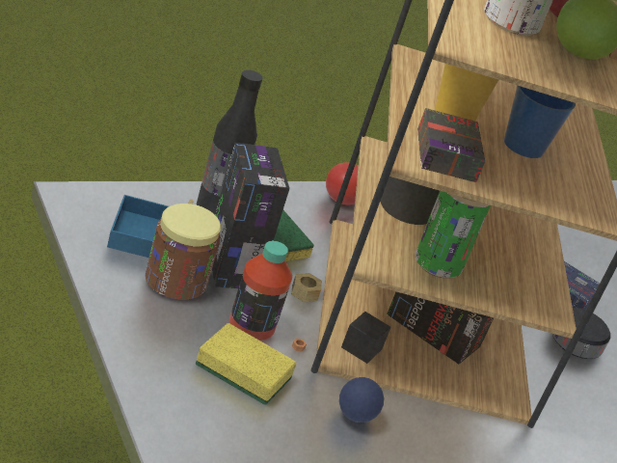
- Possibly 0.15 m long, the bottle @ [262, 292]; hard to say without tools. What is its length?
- 0.13 m
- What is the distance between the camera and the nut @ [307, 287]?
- 1.62 m
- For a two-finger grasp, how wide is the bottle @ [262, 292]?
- 0.06 m
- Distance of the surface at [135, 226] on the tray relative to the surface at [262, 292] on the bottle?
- 0.27 m
